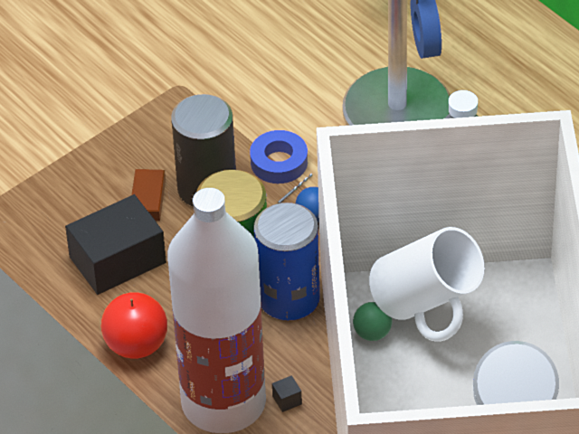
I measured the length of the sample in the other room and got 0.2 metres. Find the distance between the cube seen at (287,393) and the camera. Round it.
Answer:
2.9 metres.
